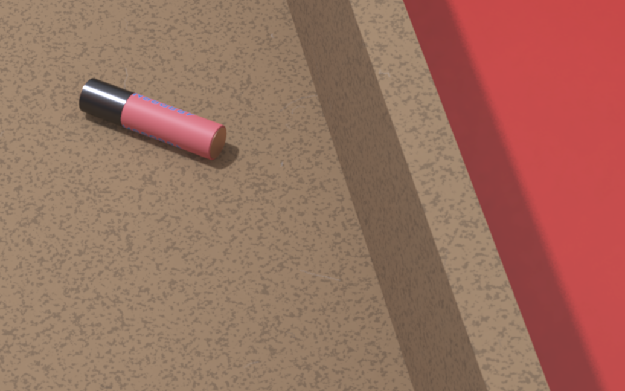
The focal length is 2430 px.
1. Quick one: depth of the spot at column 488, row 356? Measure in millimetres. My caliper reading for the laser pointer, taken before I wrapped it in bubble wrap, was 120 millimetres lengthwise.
553
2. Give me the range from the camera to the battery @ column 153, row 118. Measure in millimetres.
697
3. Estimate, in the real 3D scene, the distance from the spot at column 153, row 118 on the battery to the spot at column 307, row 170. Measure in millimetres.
47
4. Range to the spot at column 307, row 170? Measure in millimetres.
695
